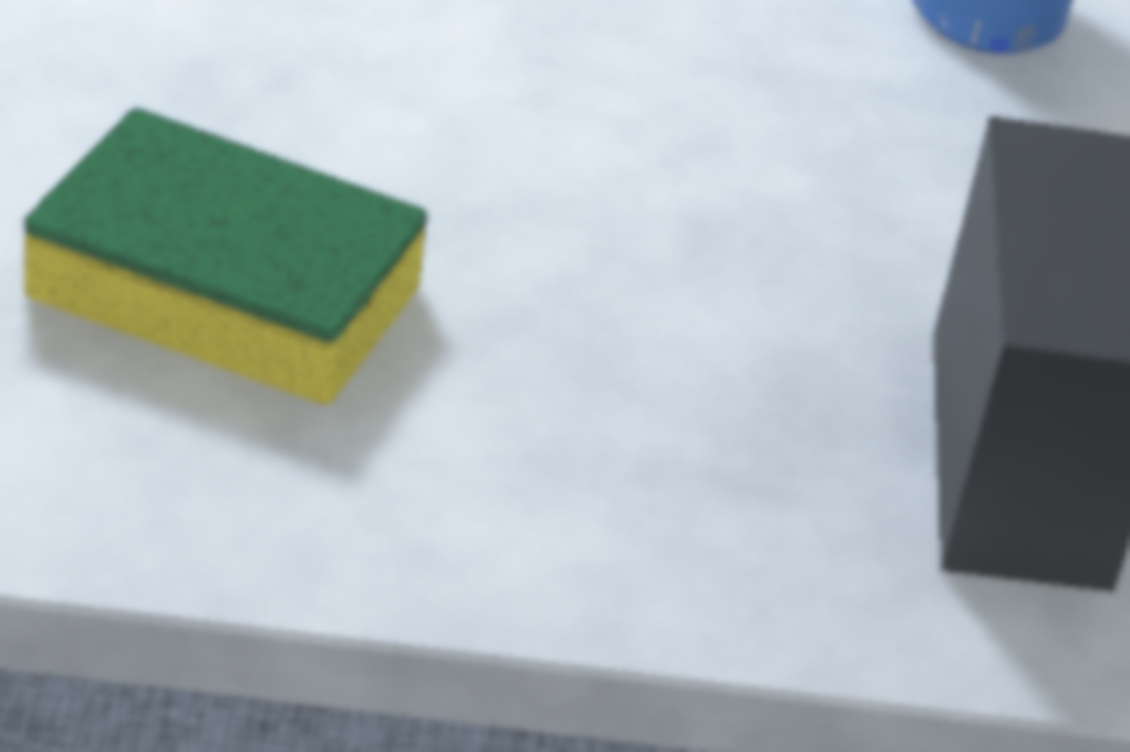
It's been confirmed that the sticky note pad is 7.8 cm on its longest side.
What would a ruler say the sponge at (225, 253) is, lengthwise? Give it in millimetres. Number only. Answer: 111
